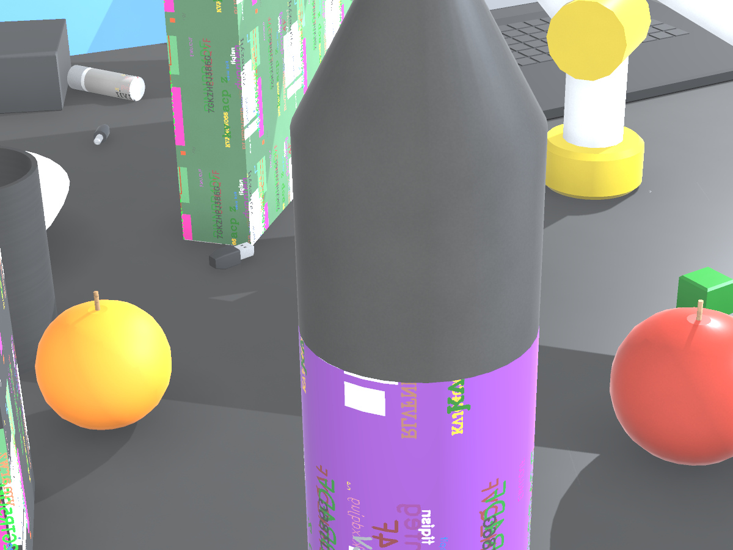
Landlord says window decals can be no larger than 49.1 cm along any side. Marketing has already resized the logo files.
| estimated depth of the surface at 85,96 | 121.4 cm. |
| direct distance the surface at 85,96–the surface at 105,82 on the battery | 2.7 cm. |
